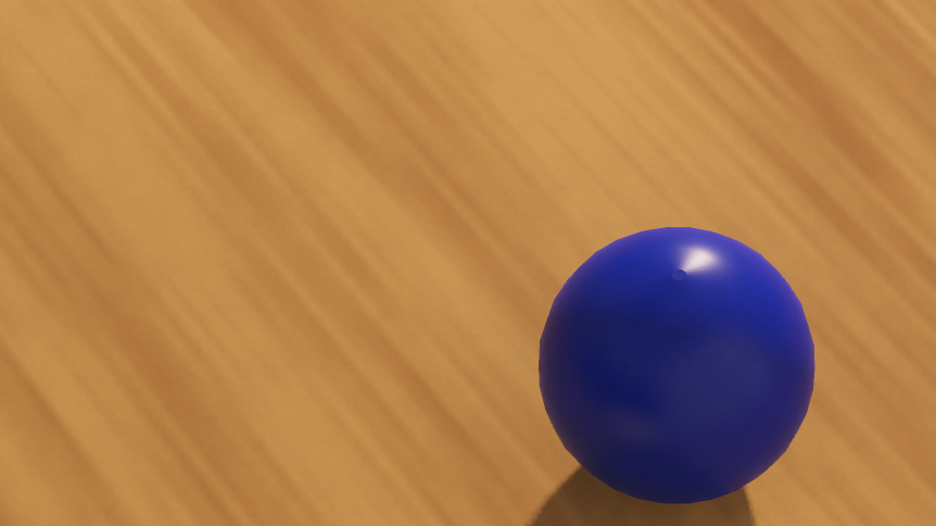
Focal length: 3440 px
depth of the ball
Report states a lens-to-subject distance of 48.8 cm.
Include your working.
Depth = 48.8 cm (as stated)
No estimate is needed, so the answer is 48.8 cm.
